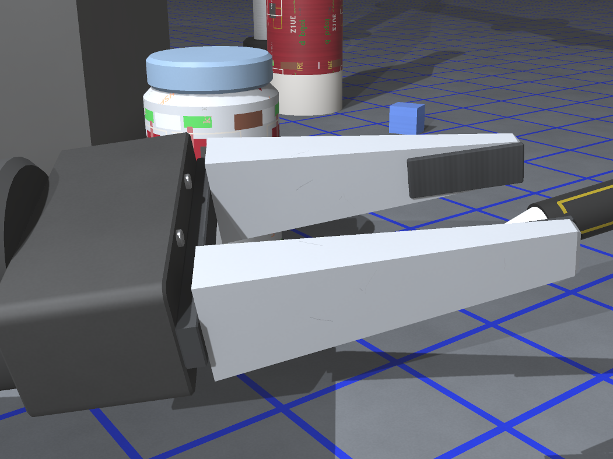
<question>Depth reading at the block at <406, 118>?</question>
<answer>~0.703 m</answer>
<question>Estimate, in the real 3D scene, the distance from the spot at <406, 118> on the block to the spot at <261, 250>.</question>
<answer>~0.509 m</answer>
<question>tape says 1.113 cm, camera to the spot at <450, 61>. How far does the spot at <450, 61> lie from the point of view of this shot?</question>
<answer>Roughly 1.113 m. The 1.113 cm figure must have the wrong number or unit.</answer>
